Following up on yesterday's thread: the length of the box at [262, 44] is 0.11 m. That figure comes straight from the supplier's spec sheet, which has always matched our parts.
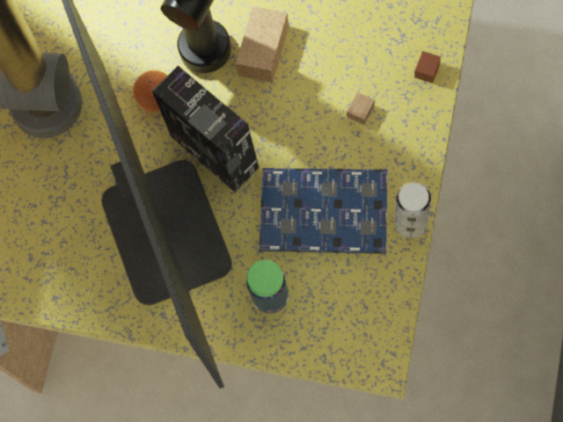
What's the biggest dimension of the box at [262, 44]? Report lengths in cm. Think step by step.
True size = 11.0 cm (as stated)
Answer: 11.0 cm
